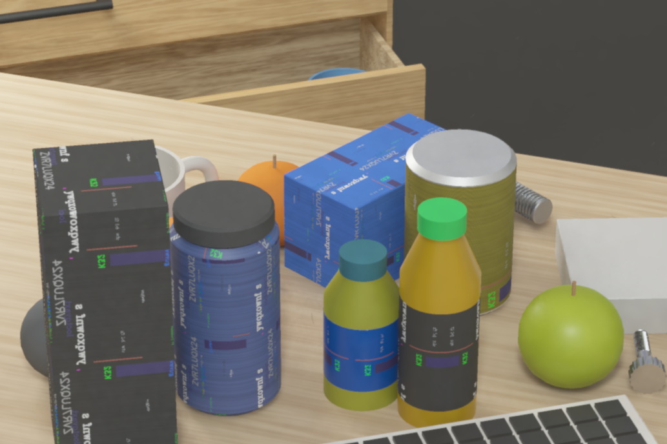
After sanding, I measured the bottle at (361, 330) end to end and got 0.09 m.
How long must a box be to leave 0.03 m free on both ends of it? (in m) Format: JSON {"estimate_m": 0.15}
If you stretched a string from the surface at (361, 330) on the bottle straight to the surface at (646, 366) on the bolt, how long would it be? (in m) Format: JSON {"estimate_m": 0.15}
